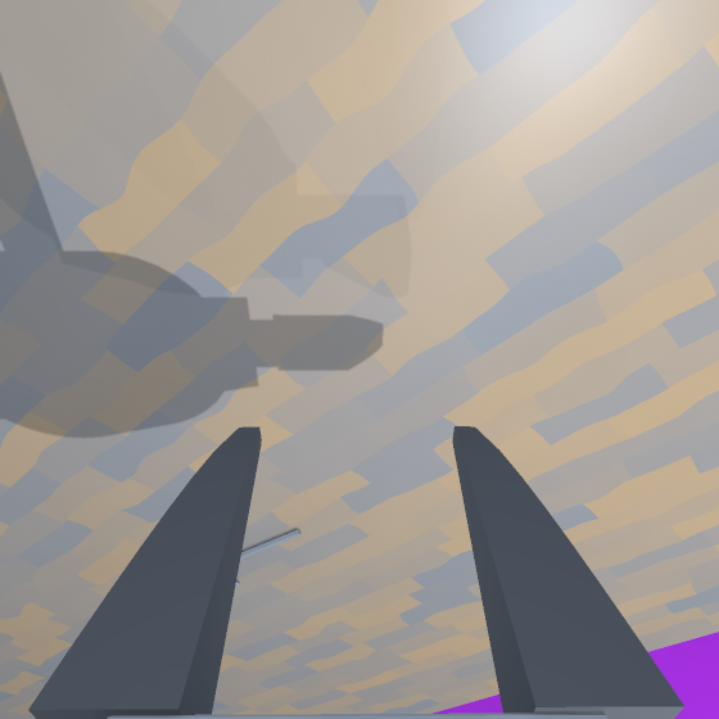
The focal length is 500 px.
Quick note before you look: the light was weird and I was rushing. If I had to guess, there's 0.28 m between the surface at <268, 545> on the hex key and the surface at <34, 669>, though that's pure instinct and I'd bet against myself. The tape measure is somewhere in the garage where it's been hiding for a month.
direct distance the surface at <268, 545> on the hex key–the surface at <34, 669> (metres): 0.3
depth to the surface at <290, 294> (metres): 0.2
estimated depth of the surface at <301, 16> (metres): 0.15
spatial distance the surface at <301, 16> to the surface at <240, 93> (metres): 0.03
